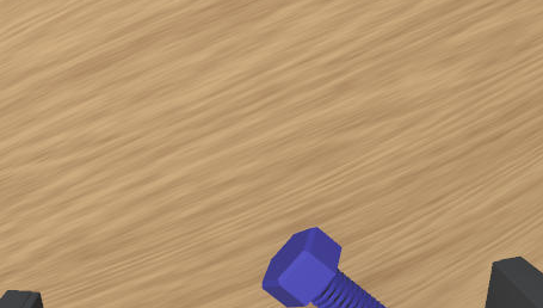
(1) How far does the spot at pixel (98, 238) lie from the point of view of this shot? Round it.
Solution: Depth: 14cm.
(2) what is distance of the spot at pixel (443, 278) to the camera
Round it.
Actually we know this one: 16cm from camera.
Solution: From what you told me, 16cm.
